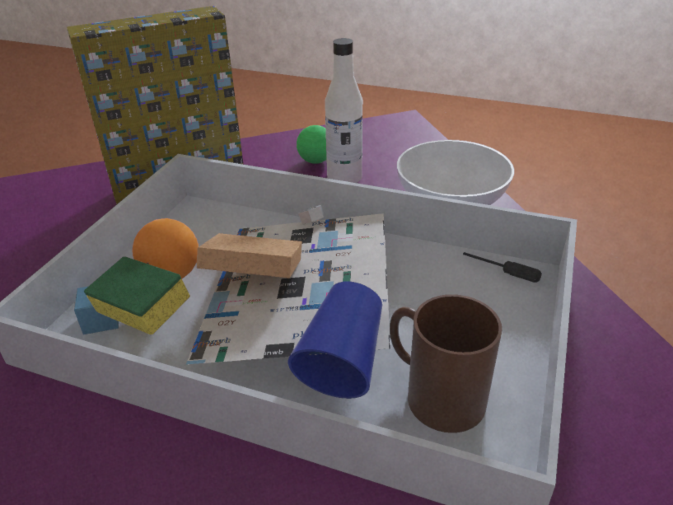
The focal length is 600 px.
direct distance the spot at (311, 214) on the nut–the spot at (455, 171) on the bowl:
301 millimetres
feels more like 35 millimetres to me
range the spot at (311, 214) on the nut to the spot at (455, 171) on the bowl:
301 millimetres
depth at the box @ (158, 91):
889 millimetres
